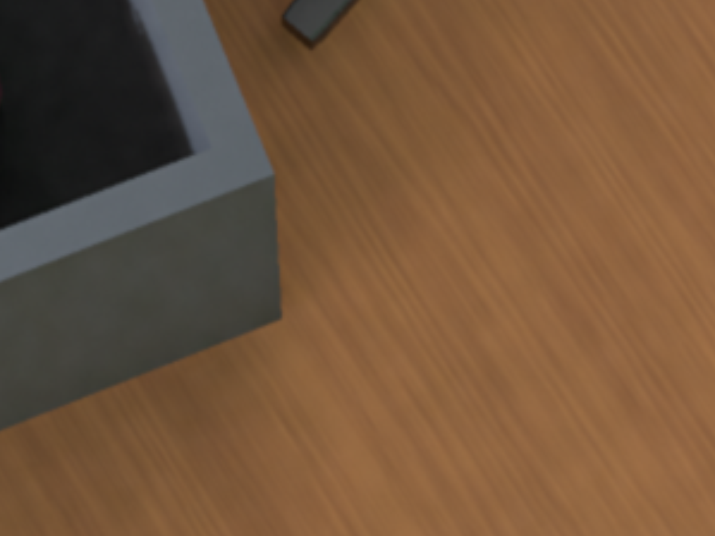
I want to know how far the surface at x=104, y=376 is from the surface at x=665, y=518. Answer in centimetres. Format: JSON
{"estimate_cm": 21}
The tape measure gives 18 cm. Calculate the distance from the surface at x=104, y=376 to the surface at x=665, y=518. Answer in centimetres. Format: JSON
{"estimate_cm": 18}
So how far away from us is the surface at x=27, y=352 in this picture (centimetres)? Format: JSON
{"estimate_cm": 57}
